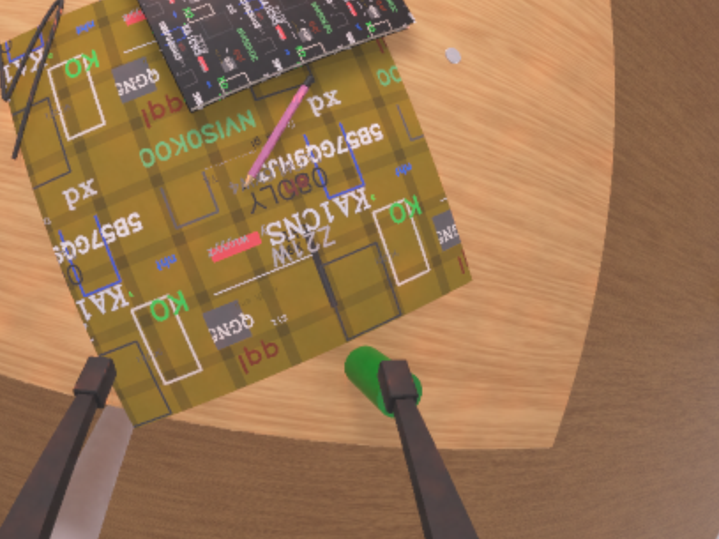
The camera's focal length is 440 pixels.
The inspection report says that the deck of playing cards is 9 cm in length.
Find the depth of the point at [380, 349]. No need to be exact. 44 cm.
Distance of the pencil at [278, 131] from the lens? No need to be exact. 38 cm.
